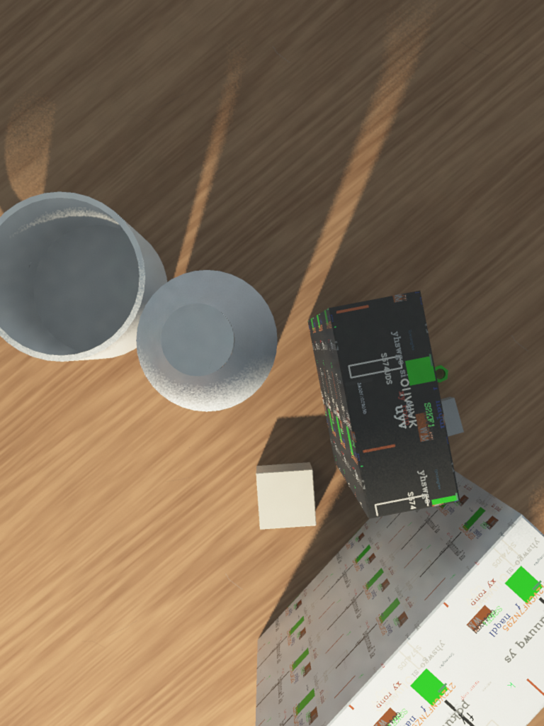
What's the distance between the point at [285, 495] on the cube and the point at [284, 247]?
About 6.1 in.
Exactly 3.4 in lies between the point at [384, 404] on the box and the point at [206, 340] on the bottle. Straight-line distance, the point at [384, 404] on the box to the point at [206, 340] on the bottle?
It comes to 3.4 in.
